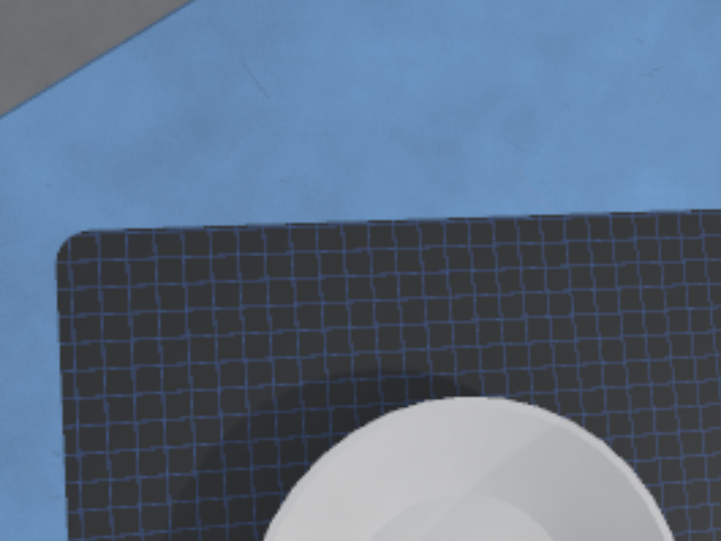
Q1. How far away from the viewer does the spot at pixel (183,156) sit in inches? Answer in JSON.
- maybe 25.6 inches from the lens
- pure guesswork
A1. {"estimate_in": 12.6}

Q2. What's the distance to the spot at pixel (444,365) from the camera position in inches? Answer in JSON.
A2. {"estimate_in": 12.4}

